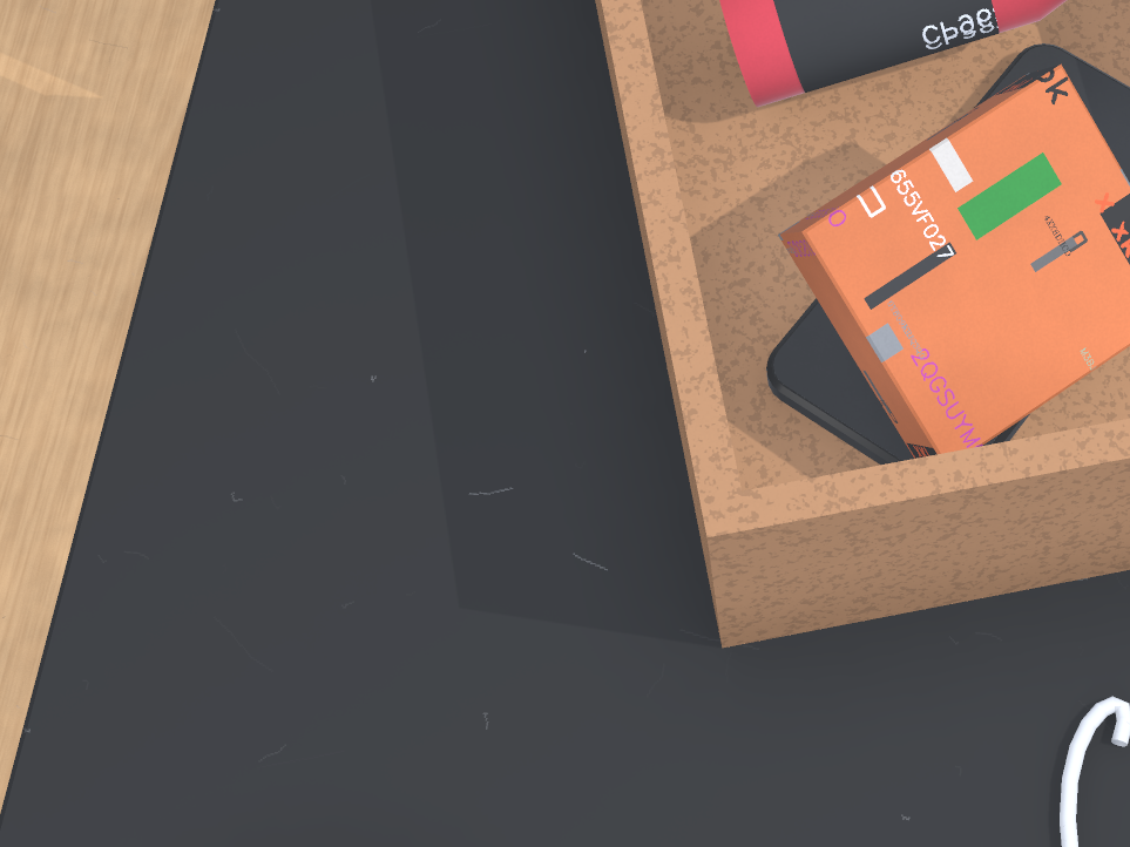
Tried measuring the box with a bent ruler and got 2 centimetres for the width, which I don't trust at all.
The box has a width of 8.7 centimetres.
